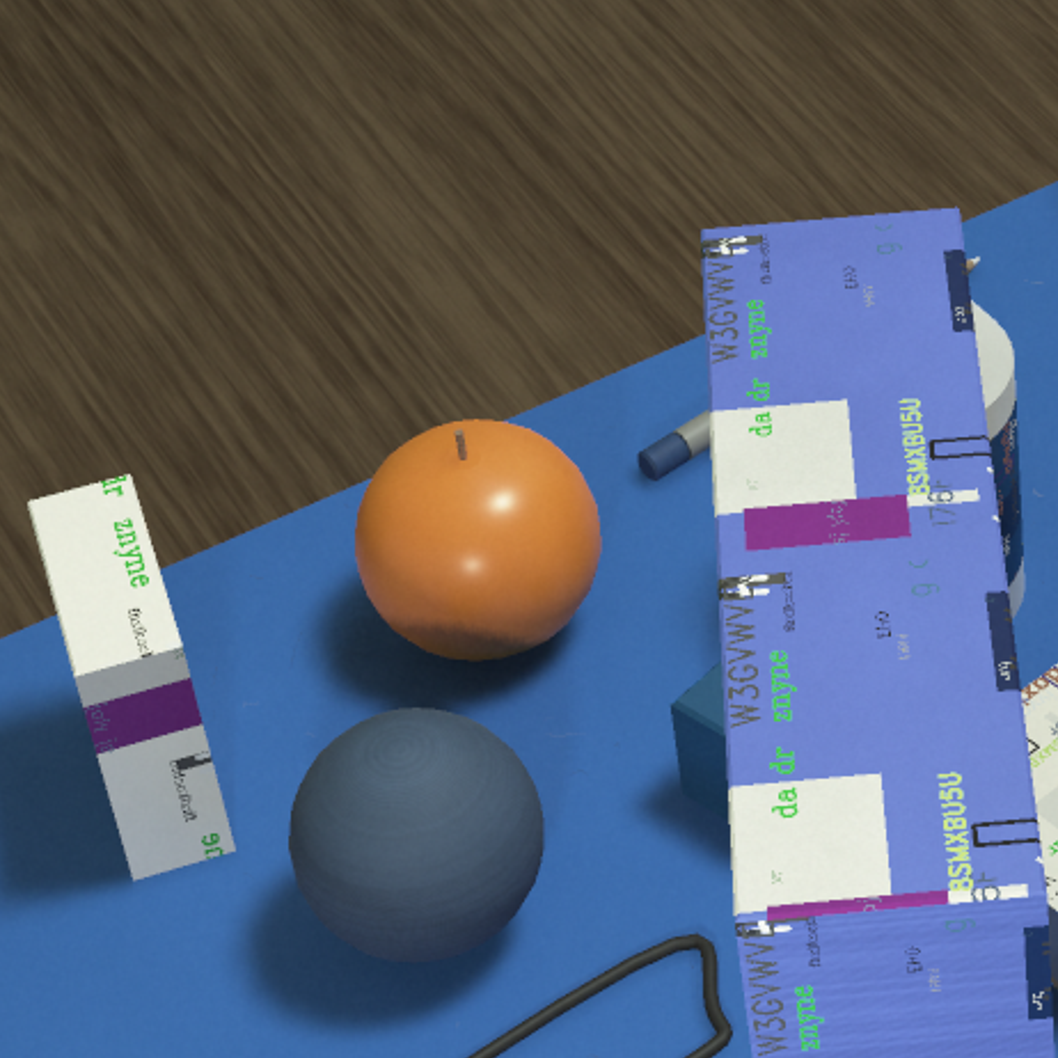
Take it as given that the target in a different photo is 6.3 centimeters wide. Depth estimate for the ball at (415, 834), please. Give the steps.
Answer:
Physical size ≈ 6.8 cm
Edge pixels: (289, 834), (543, 834)
Size in the image = 543 − 289 = 254 px
Focal length ≈ 3870 px
Depth = focal length × physical size / size in the image = 3870 × 6.8 / 254 = 103.6 cm
